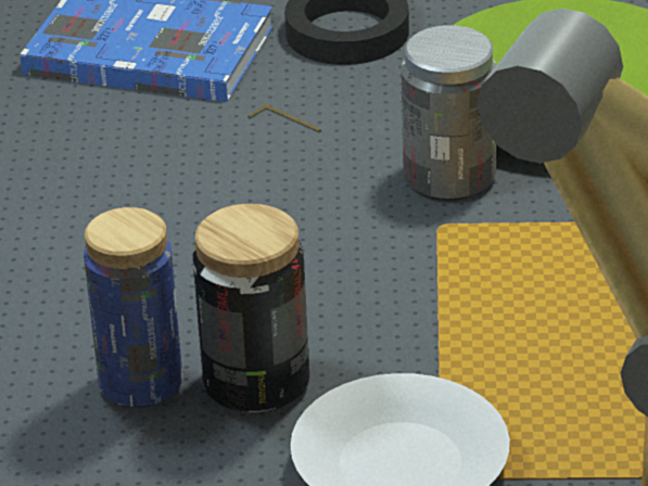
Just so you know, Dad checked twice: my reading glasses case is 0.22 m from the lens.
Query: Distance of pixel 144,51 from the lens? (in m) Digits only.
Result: 2.09
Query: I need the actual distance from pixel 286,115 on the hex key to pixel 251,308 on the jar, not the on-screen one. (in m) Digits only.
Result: 0.41
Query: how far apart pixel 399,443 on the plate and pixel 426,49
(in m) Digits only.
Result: 0.36
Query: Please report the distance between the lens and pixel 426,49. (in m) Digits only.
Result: 1.88
